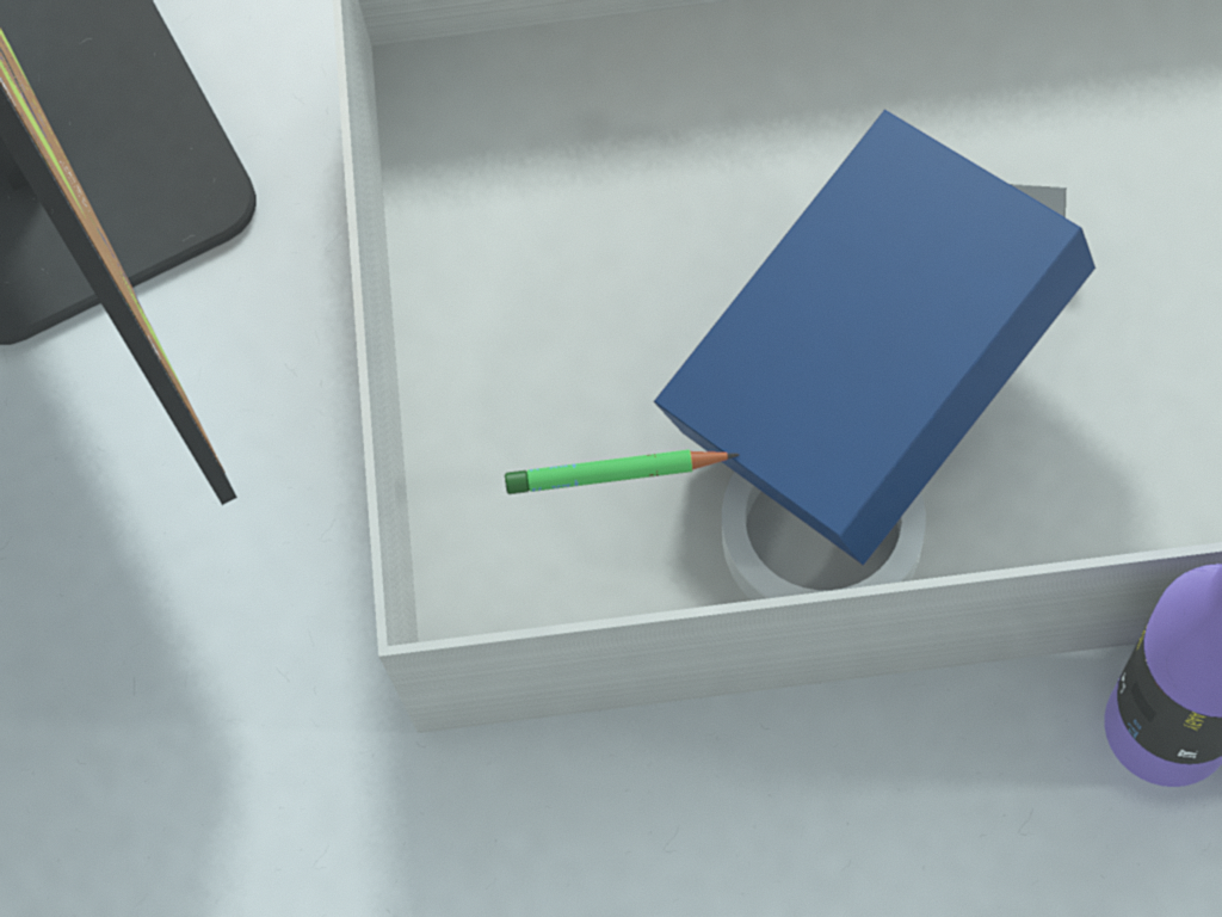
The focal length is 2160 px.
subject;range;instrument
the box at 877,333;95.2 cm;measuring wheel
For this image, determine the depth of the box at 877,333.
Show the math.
Depth = 95.2 cm (from the question)
There's nothing to calculate: the depth is 95.2 cm.
